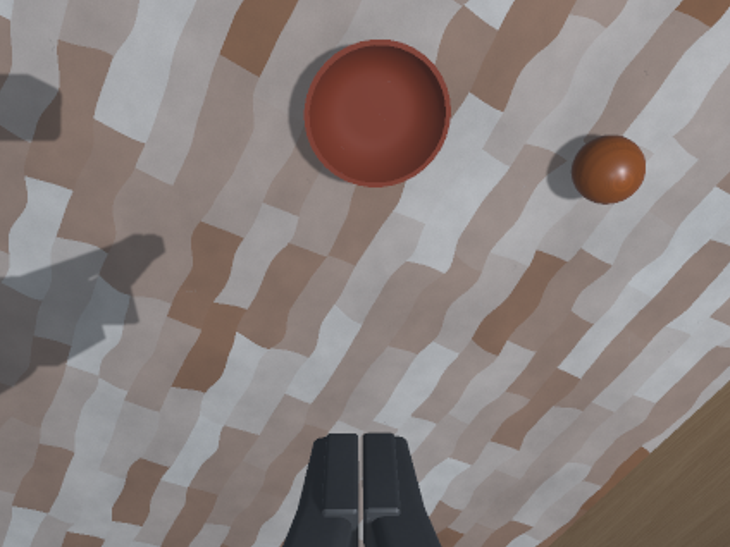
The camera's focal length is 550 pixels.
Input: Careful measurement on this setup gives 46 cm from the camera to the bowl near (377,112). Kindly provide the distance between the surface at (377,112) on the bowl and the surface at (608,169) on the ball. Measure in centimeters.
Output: 19.3 cm
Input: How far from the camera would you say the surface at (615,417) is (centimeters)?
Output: 66.6 cm
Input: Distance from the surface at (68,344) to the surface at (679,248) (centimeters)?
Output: 62.5 cm
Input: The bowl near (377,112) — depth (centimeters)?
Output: 46 cm
